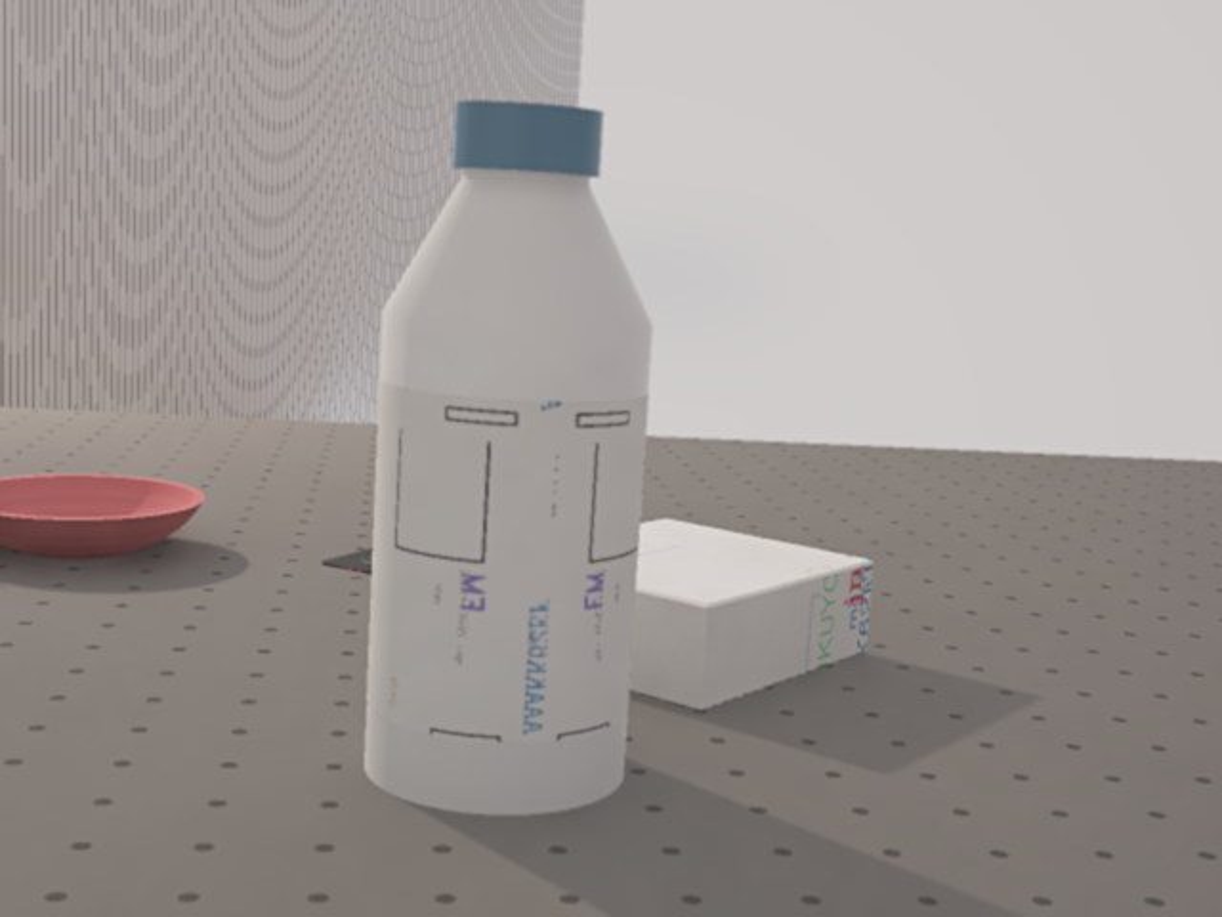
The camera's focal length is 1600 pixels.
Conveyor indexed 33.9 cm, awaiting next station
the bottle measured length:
13.9 cm
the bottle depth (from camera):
30.8 cm
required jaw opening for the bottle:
5.3 cm
